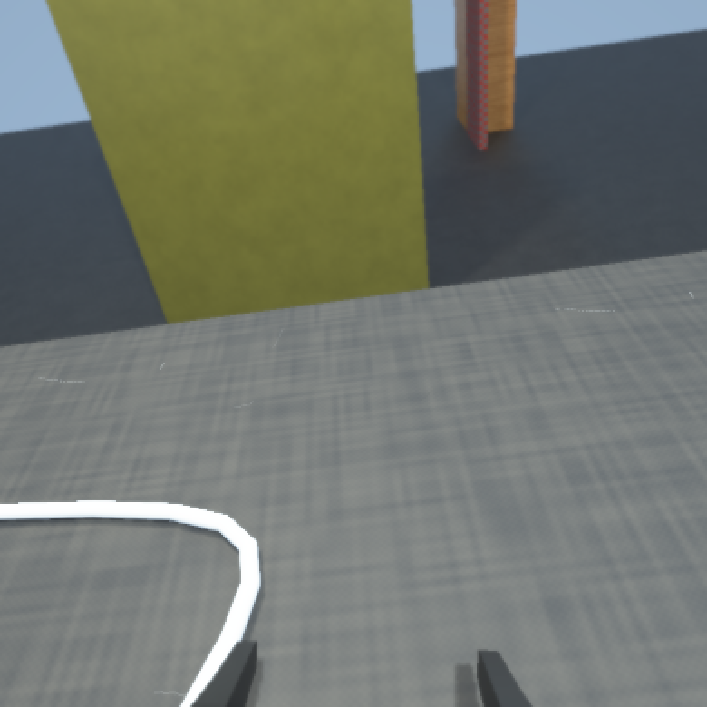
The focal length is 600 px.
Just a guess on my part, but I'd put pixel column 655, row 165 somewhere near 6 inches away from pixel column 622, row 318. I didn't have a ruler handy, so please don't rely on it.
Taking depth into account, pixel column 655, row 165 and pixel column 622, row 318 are 90 inches apart.
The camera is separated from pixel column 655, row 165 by 87 inches.
